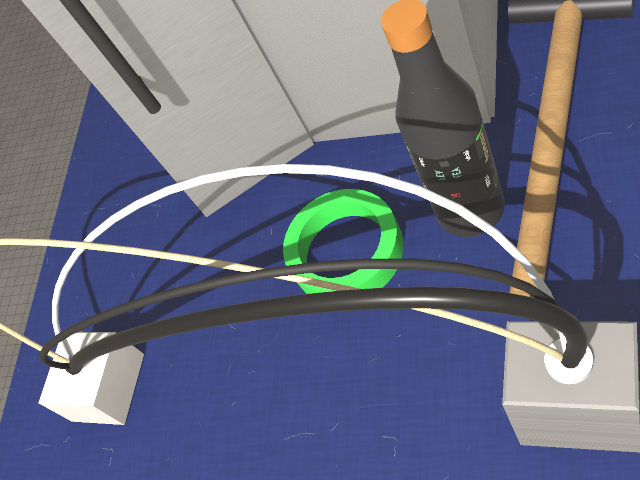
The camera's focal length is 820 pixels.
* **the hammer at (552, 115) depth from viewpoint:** 27 in
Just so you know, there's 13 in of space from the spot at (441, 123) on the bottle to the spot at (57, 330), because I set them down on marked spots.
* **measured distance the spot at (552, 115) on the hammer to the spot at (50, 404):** 19 in
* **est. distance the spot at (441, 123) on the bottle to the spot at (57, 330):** 13 in
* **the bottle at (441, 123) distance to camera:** 22 in
